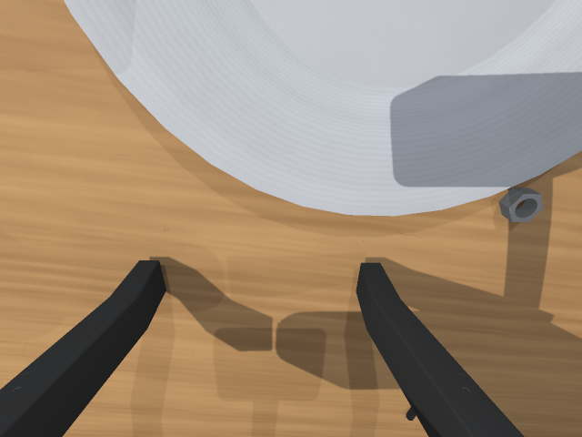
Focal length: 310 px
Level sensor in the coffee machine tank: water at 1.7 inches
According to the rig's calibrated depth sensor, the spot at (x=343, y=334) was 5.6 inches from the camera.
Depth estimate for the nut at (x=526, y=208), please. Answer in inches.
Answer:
~4.4 inches
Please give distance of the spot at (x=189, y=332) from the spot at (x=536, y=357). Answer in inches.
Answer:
~6.8 inches
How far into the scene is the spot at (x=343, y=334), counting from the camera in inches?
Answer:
5.6 inches
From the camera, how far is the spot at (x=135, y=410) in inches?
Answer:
~6.4 inches
